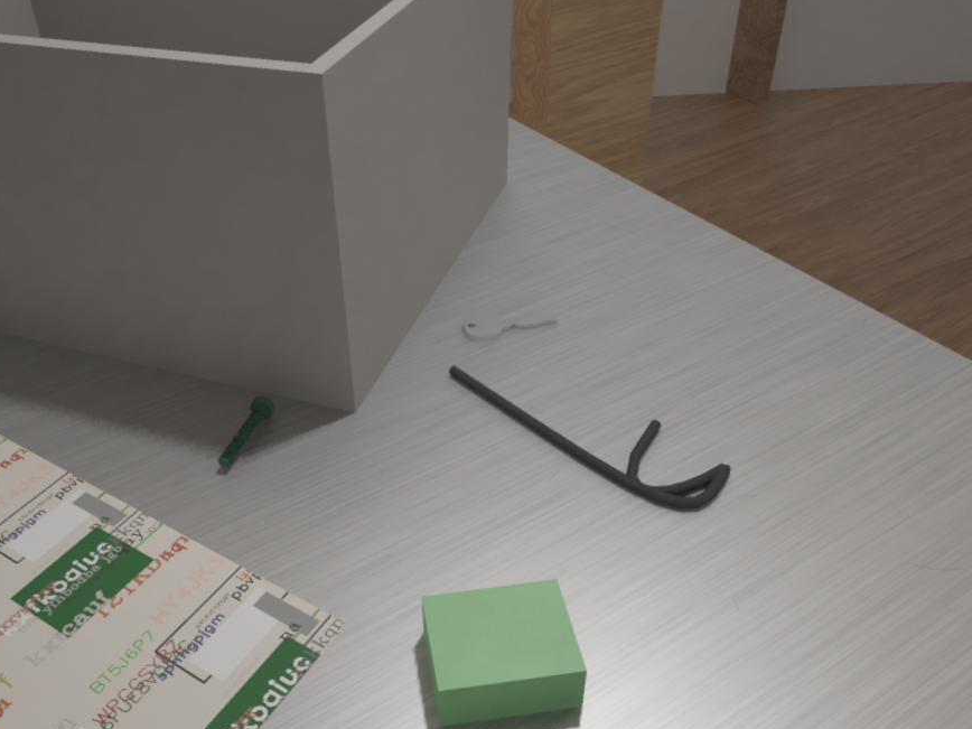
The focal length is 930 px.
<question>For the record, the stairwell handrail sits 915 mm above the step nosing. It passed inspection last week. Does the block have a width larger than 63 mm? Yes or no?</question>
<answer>no</answer>
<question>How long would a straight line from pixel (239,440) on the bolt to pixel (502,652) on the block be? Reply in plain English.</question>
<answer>Approximately 170 mm.</answer>
